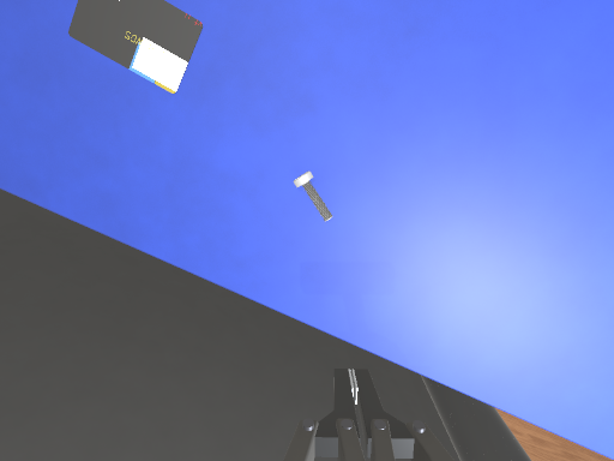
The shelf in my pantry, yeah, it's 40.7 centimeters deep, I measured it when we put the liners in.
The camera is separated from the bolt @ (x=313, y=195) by 24 centimeters.
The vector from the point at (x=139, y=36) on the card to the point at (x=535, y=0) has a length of 27.8 centimeters.
